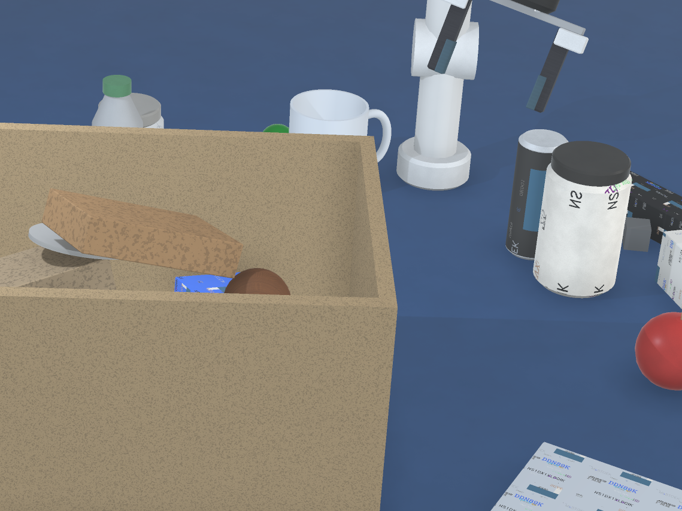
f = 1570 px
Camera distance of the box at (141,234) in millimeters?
1240 millimetres
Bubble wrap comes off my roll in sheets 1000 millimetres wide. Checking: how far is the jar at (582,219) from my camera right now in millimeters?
1572 millimetres
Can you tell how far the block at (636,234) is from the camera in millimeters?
1711 millimetres
